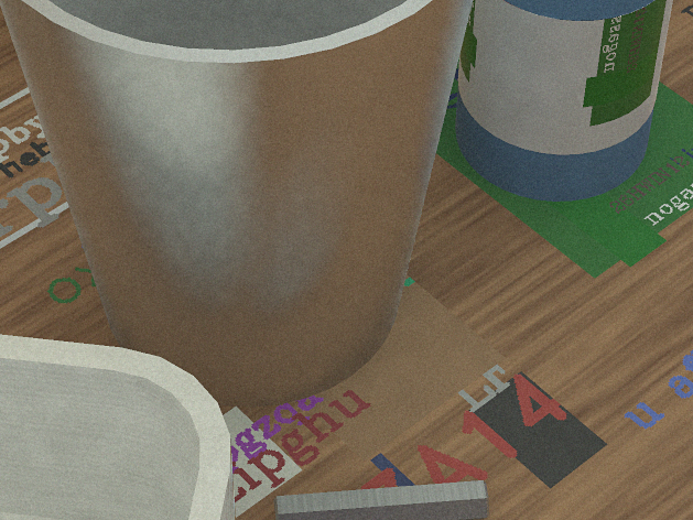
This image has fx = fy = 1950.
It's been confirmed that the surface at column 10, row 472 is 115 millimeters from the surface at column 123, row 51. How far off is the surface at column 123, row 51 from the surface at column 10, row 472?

115 millimeters

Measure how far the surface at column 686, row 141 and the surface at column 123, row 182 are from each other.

188 millimeters

